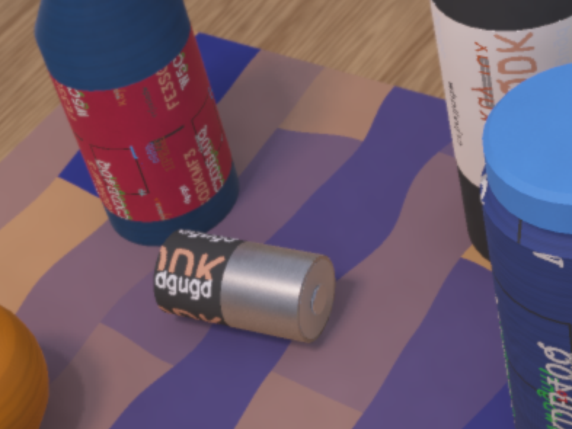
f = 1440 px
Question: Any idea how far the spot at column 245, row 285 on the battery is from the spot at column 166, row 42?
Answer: Estimated: 9.4 cm.

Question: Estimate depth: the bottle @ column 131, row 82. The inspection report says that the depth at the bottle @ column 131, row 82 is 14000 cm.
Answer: I think there's been a mix-up: it looks like 53.2 cm, not 14000 cm.

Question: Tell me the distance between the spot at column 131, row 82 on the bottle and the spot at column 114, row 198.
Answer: Roughly 6.4 cm.

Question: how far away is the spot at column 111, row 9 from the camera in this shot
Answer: Close to 52 cm.

